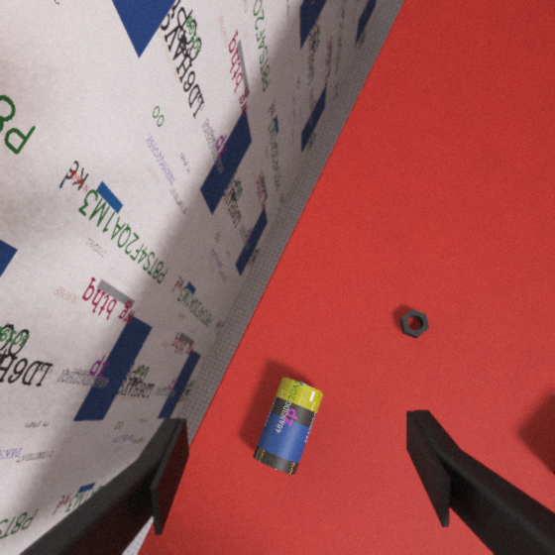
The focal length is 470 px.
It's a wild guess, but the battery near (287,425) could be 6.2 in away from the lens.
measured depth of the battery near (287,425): 13 in
